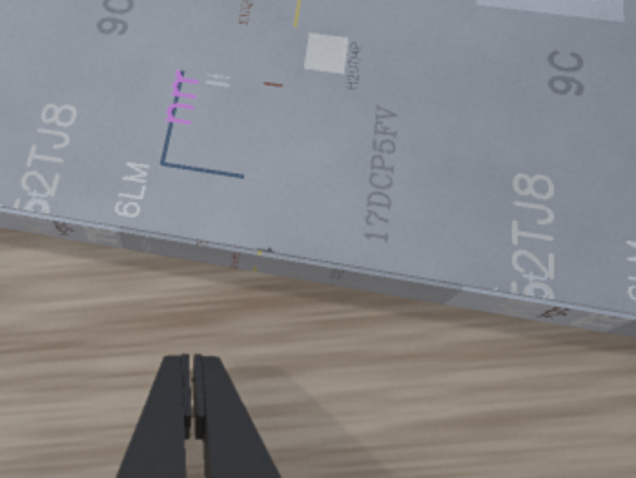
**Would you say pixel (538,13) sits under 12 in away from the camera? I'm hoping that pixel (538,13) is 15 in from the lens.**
Yep

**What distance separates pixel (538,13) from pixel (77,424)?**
Approximately 6 in

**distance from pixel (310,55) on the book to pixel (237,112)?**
Approximately 1 in

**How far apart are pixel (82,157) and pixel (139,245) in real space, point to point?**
Approximately 1 in

